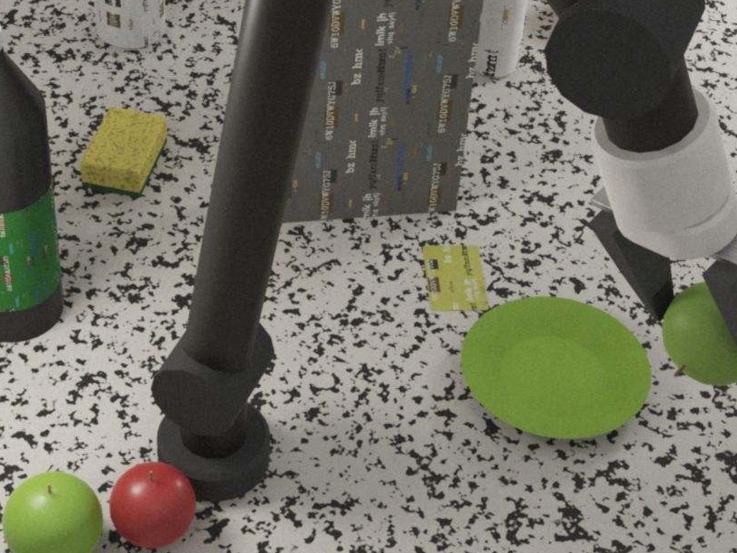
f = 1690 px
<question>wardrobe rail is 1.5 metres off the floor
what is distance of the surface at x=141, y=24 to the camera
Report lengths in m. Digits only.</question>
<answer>1.788</answer>
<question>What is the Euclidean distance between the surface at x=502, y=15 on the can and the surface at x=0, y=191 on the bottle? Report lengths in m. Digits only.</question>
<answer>0.611</answer>
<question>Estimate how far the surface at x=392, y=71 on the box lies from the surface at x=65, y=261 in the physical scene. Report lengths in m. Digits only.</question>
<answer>0.353</answer>
